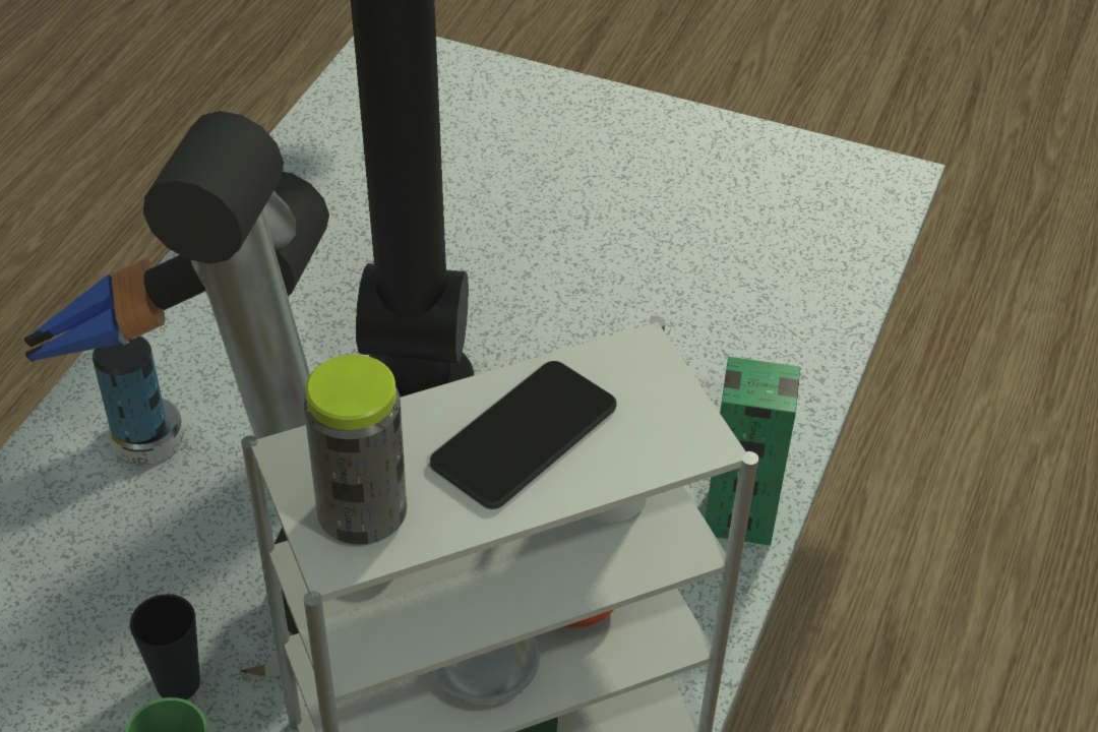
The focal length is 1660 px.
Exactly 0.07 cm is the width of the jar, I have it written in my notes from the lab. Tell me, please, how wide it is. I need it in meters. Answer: 0.07 cm can't be right. It looks like about 0.07 metres.
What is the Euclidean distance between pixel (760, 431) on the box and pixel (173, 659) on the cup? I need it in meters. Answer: It comes to 0.64 metres.
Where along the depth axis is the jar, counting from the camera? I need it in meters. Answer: Looks like 1.22 metres.
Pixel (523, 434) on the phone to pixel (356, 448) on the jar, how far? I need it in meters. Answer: Straight line: 0.2 metres.
